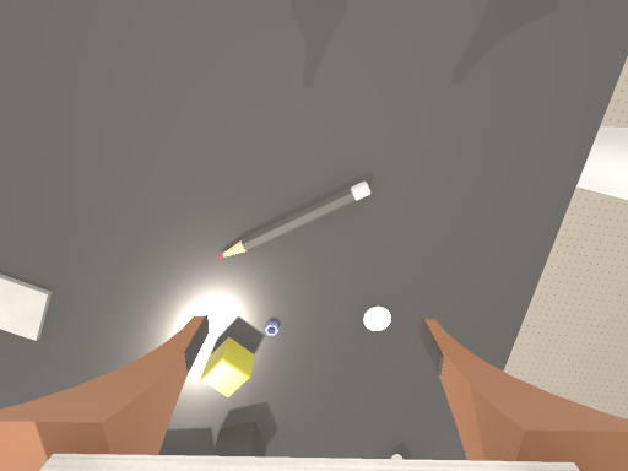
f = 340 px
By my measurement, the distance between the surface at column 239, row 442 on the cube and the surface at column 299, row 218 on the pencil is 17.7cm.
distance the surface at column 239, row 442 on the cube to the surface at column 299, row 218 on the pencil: 17.7cm
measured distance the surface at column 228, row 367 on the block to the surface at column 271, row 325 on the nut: 3.7cm
